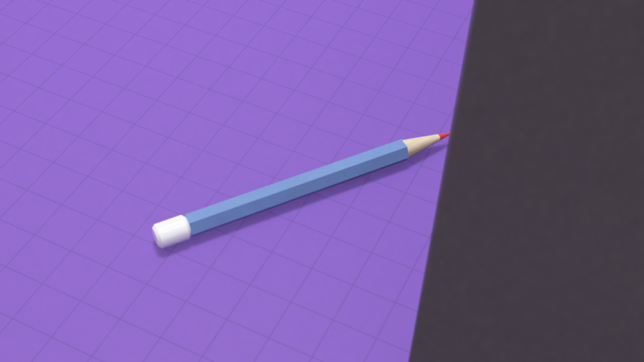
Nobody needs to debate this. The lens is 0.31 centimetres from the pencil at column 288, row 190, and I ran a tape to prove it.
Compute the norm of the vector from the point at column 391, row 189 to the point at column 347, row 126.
Looks like 3.4 centimetres.

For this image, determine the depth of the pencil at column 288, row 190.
That 0.31 centimetres doesn't fit this picture. I'd estimate 30.2 centimetres.

